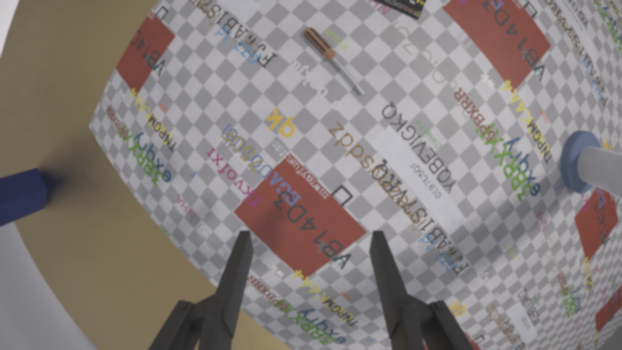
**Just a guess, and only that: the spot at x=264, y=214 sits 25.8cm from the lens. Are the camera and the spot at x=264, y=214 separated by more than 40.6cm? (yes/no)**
no

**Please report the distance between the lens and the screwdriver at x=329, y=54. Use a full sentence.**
The distance between the lens and the screwdriver at x=329, y=54 is 25.2cm.

